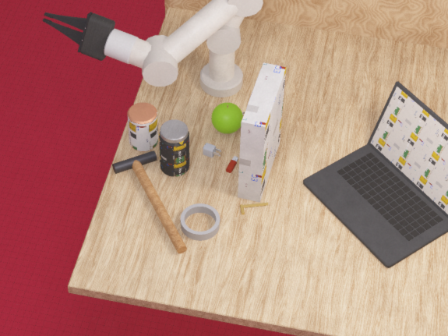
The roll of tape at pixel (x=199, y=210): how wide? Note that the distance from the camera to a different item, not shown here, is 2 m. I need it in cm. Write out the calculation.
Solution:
Depth ≈ 261.9 cm
Opposite edges: (181, 222), (219, 222)
Apparent size = 219 − 181 = 38 px
Focal length ≈ 1100 px
Real size = depth × apparent size / focal length = 261.9 × 38 / 1100 = 9.0 cm
